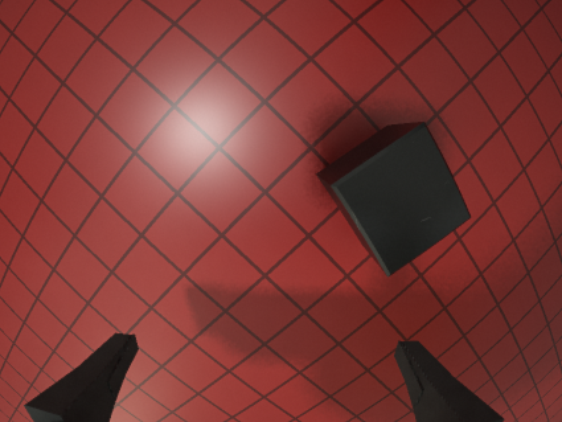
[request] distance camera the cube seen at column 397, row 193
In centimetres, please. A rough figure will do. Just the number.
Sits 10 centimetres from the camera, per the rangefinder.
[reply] 10
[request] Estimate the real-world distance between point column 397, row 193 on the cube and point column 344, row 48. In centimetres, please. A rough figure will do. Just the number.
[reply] 7
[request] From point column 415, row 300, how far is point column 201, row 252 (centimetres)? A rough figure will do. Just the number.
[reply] 11
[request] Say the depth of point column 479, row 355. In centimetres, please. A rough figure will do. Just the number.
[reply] 16
